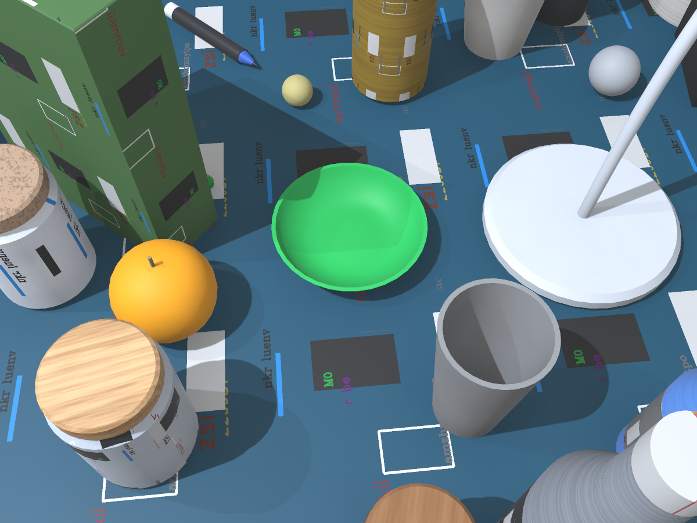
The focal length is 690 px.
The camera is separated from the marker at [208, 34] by 25.3 inches.
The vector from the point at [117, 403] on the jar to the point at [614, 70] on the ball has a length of 18.8 inches.
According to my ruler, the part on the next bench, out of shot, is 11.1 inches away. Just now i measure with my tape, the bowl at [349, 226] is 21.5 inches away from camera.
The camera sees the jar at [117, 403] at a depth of 14.1 inches.
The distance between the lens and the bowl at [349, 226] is 21.5 inches.
